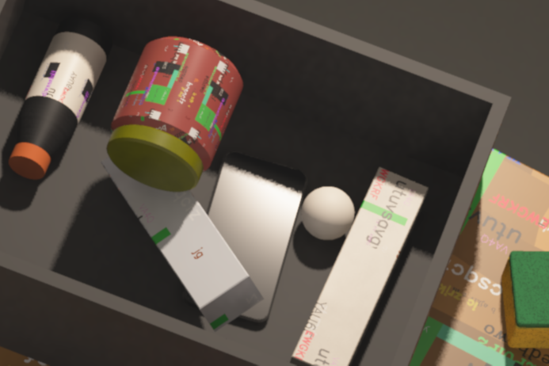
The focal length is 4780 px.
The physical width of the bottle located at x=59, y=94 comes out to 0.04 m.
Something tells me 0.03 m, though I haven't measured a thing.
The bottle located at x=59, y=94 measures 0.04 m across.
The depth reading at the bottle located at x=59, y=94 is 3.73 m.
